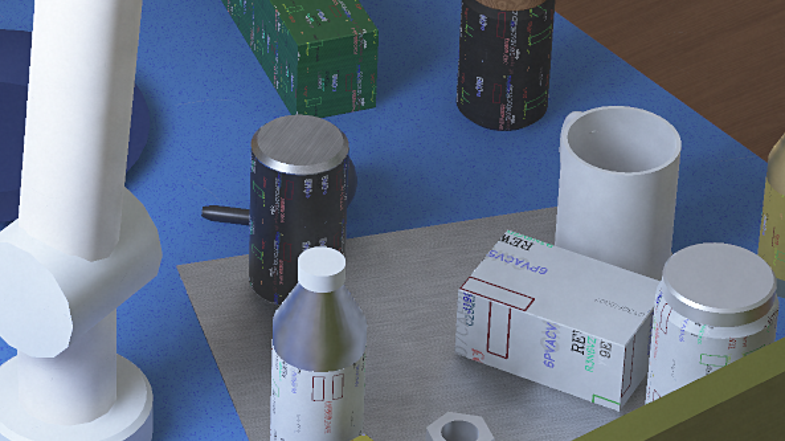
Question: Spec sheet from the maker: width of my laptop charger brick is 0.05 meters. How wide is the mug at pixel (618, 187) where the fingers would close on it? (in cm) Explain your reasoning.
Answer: Depth ≈ 258.8 cm
Endpoints: (559, 185), (675, 196)
Apparent size = √((675 − 559)² + (196 − 185)²) = 117 px
Focal length ≈ 3830 px
Real size = depth × apparent size / focal length = 258.8 × 117 / 3830 = 7.9 cm
